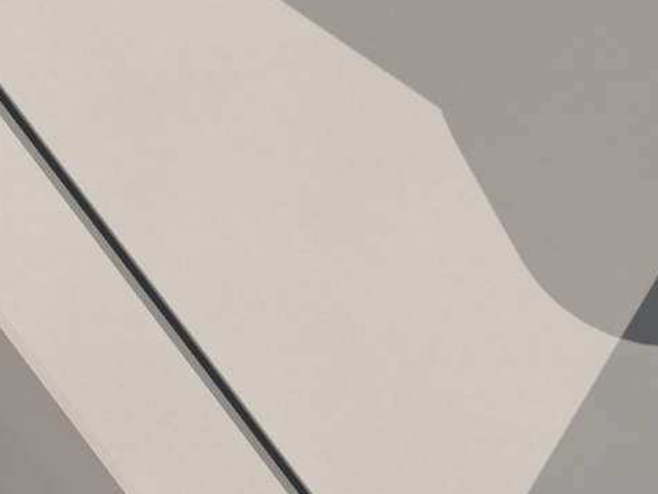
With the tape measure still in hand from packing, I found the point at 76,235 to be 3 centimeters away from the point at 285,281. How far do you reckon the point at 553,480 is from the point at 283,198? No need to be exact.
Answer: 6 centimeters
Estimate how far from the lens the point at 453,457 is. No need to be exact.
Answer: 98 centimeters
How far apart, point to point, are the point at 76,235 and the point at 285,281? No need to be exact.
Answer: 3 centimeters
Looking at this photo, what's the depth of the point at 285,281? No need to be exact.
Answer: 99 centimeters
